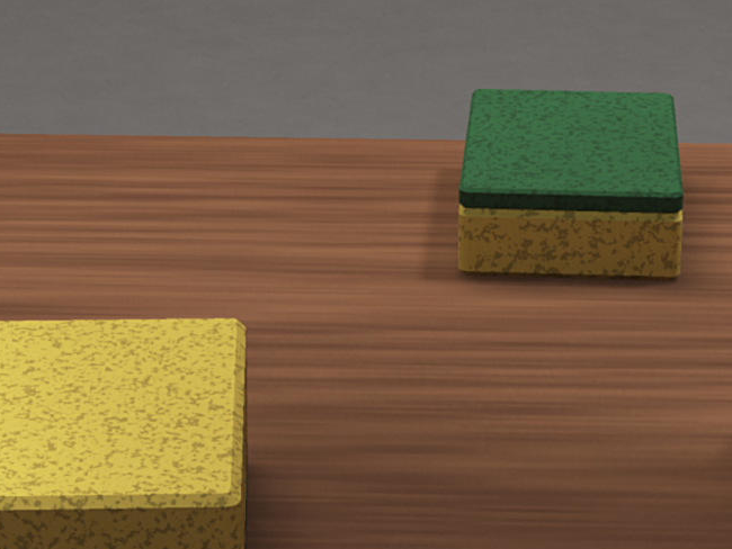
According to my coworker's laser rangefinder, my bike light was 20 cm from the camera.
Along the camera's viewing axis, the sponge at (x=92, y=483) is 53.3 cm out.
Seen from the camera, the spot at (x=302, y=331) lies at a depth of 70.1 cm.
